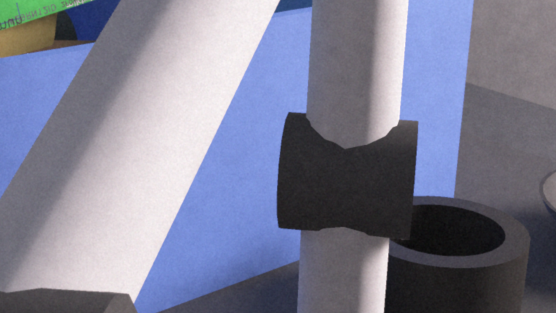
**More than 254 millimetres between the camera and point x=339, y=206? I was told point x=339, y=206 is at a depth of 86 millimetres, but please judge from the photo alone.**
yes

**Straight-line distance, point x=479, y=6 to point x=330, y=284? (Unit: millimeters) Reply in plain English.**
~3537 millimetres

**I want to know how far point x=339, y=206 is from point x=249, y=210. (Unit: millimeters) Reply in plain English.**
Close to 184 millimetres.

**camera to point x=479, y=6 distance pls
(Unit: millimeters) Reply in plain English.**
3862 millimetres.

